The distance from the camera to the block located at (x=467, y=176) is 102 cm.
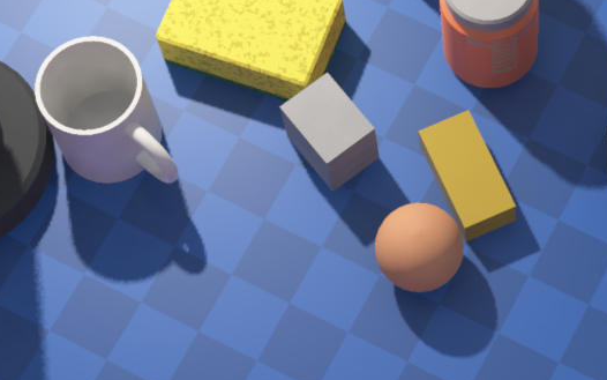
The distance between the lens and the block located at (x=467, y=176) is 102 cm.
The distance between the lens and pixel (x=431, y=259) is 99 cm.
